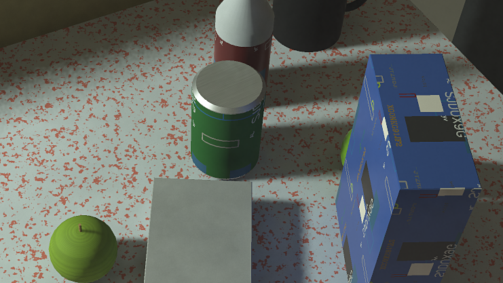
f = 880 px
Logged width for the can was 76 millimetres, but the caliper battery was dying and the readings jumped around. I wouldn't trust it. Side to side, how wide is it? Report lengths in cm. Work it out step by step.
Depth ≈ 88.4 cm
Endpoints: (191, 117), (262, 122)
Size in the image = √((262 - 191)² + (122 - 117)²) = 71 px
Actual size = depth × size in the image / focal length = 88.4 × 71 / 880 = 7.1 cm
